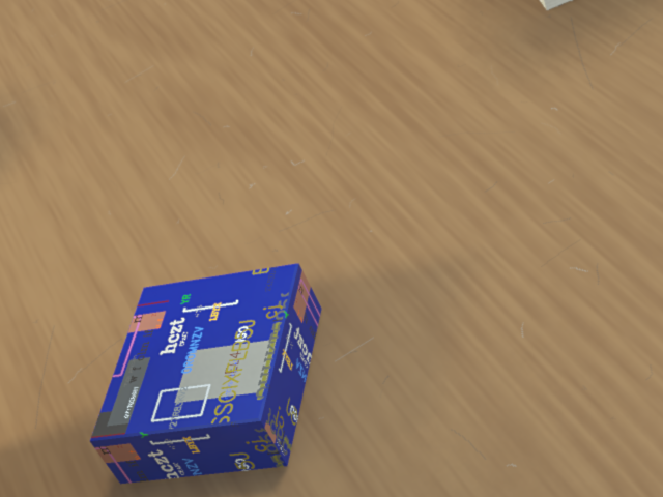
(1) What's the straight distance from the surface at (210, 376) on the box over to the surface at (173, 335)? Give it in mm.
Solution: 32
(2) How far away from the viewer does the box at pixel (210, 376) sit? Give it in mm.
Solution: 513
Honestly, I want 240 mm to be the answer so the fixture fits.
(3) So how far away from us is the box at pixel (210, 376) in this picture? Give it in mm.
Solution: 513
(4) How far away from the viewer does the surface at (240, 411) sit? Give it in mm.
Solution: 494
